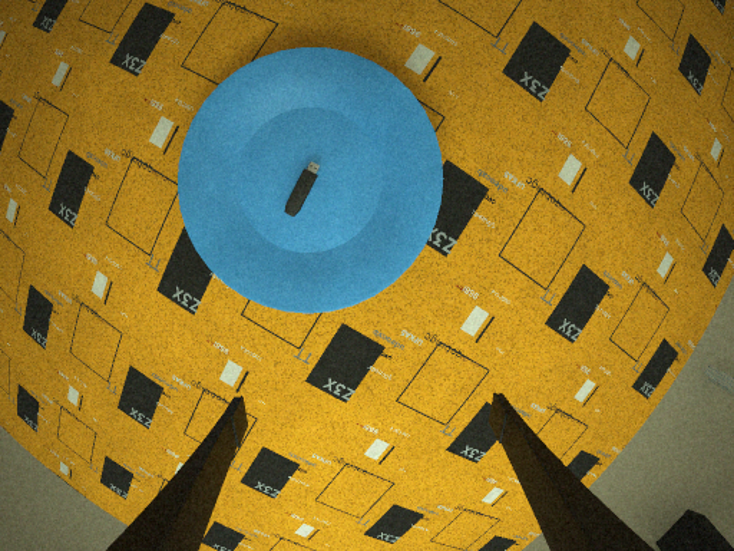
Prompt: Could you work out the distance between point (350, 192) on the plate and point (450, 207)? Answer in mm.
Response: 78

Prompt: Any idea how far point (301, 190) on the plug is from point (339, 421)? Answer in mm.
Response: 203

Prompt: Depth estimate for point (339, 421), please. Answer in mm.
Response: 323

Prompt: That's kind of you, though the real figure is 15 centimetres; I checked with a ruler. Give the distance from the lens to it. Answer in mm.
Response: 150

